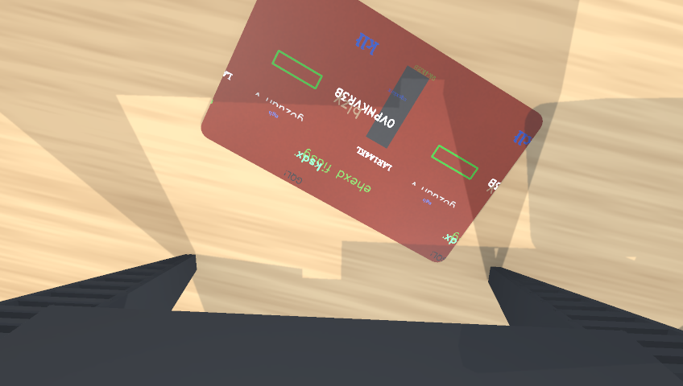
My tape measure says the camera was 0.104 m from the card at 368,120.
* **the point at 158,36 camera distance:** 0.1 m
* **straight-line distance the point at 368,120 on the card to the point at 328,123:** 0.012 m
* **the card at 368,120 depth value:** 0.104 m
